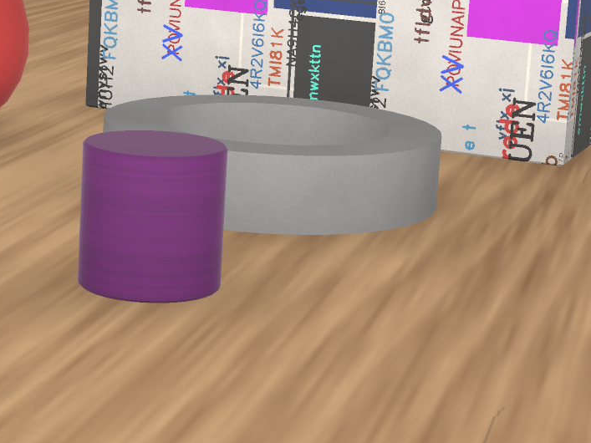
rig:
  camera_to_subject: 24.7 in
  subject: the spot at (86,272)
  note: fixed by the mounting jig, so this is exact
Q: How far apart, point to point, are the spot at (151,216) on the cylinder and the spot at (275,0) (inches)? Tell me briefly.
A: It comes to 13.6 in.
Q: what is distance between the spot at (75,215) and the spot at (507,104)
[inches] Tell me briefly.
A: I get 10.2 in.
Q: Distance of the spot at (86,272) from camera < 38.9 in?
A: Yes.
